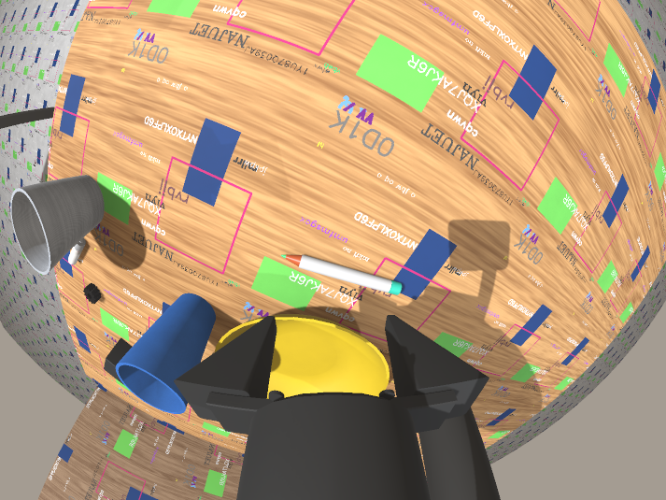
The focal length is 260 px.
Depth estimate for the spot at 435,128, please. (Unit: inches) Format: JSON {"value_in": 6.9}
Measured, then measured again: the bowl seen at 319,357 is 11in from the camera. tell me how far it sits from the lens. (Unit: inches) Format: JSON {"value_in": 11}
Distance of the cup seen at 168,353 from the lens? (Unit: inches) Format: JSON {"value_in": 6.7}
